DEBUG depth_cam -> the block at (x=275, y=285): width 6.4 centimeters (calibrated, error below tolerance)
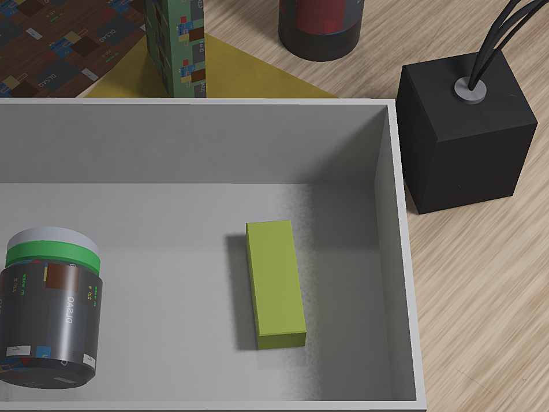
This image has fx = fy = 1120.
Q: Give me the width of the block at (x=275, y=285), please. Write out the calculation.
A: Real span = 6.4 cm (from the question)
Answer: 6.4 cm
